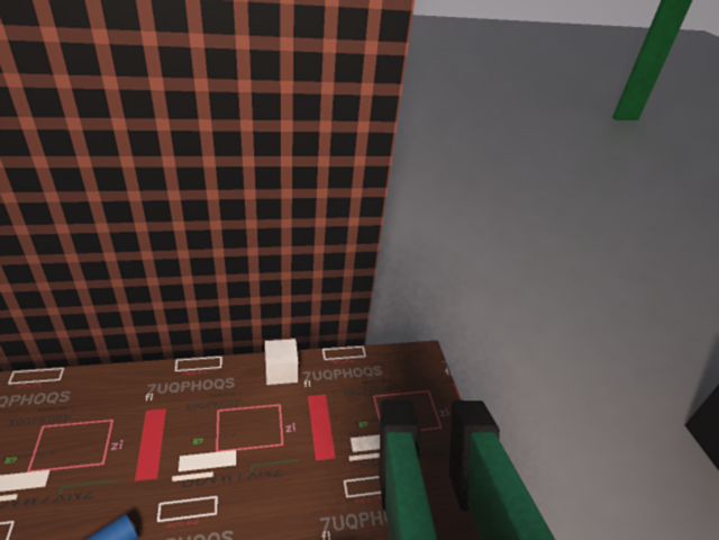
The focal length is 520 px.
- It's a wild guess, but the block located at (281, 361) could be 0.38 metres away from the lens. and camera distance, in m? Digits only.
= 0.507
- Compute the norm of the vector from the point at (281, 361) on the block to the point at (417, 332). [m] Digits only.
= 1.051
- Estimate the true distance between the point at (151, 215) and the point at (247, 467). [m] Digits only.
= 0.471
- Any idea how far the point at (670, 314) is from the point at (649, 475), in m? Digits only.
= 0.661
